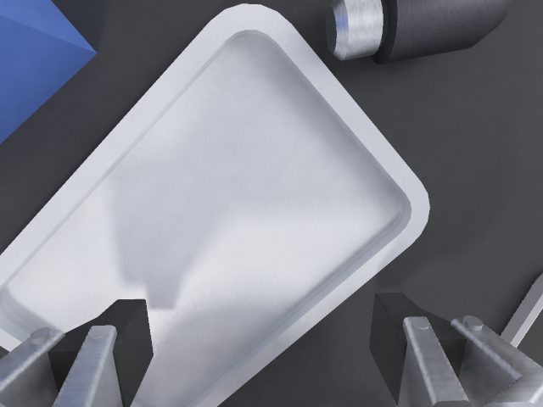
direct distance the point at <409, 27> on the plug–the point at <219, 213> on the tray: 0.078 m
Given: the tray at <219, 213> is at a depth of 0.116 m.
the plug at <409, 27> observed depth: 0.084 m
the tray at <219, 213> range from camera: 0.116 m
